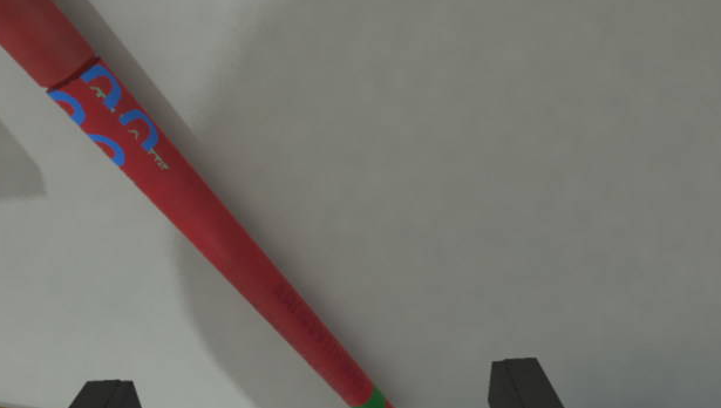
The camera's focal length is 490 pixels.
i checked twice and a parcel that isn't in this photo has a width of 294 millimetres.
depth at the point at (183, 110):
79 millimetres
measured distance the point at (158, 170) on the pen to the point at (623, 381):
139 millimetres
